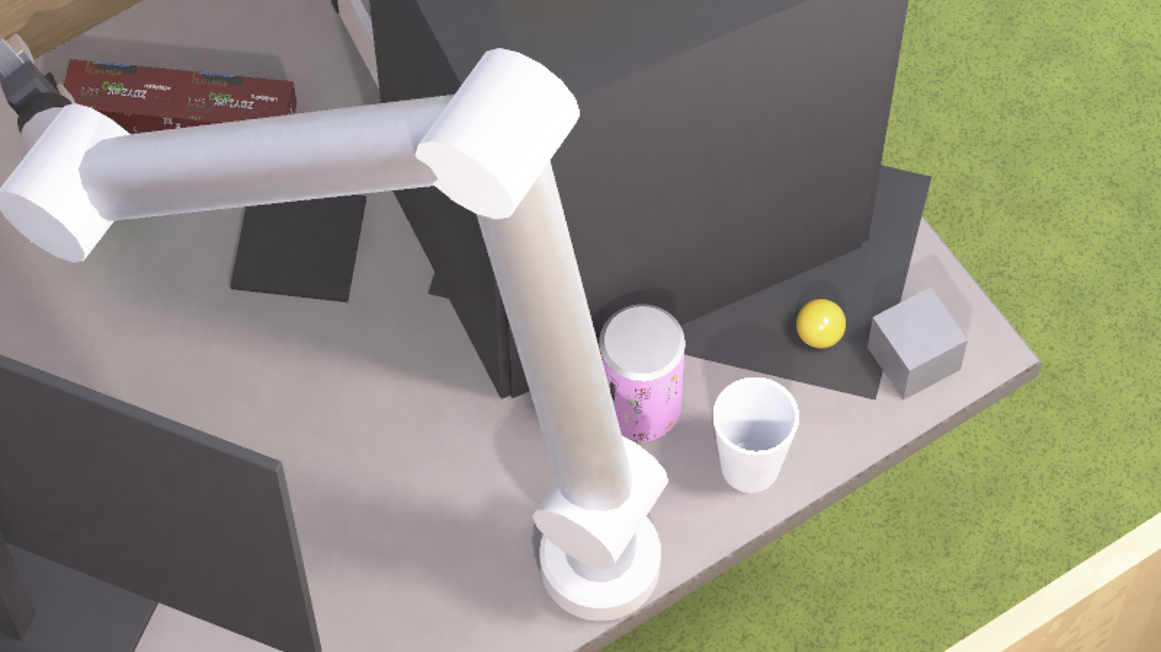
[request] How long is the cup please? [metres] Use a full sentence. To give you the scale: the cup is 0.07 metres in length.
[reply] The longest visible dimension of the cup is 0.07 metres.
